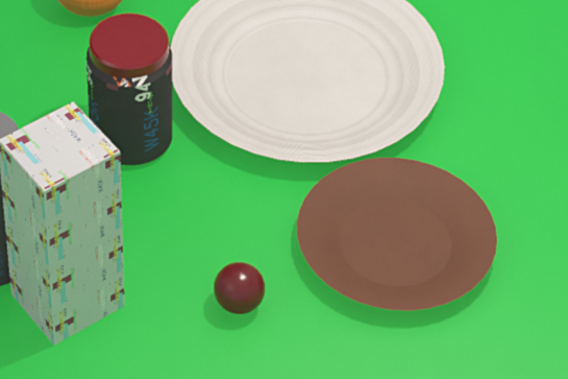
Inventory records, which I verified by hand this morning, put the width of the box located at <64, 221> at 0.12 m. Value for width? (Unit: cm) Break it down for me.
Actual size = 12.0 cm (as stated)
No estimate is needed, so the answer is 12.0 cm.
